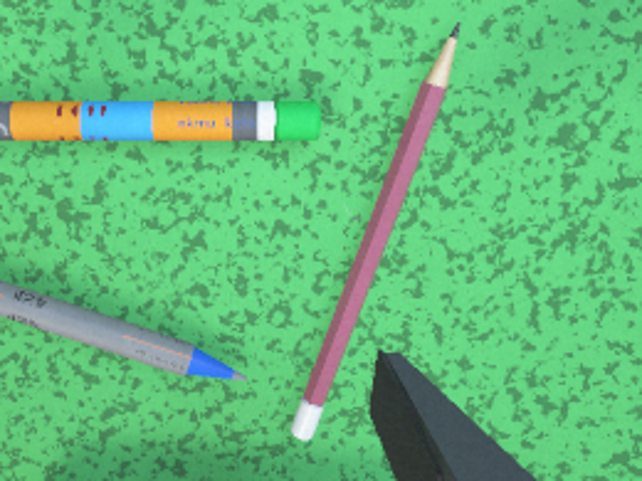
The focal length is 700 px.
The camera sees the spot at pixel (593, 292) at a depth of 228 mm.
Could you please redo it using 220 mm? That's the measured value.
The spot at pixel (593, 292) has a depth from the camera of 220 mm.
